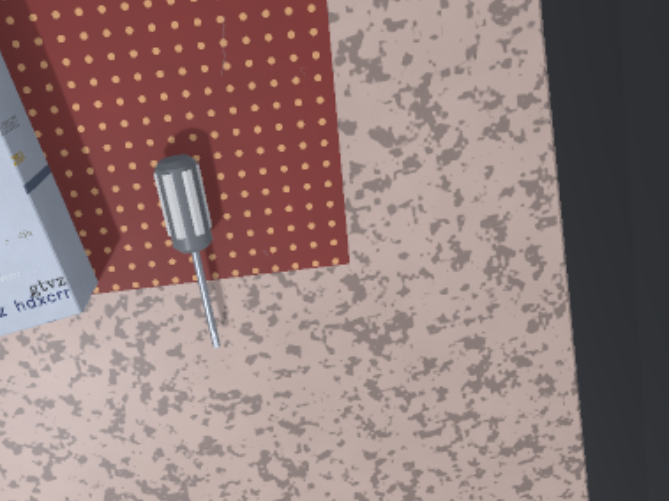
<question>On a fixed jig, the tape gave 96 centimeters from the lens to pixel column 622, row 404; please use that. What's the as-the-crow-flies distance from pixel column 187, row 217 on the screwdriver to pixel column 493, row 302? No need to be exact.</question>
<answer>Straight-line distance, pixel column 187, row 217 on the screwdriver to pixel column 493, row 302: 23 centimeters.</answer>
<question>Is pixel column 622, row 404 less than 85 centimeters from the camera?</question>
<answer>no</answer>
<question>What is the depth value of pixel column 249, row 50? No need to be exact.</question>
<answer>The depth of pixel column 249, row 50 is 44 centimeters.</answer>
